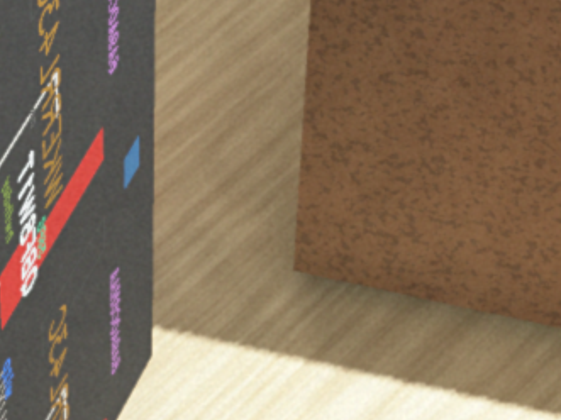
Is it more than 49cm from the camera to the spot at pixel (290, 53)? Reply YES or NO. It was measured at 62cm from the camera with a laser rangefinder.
YES
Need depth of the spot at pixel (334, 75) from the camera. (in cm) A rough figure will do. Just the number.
54
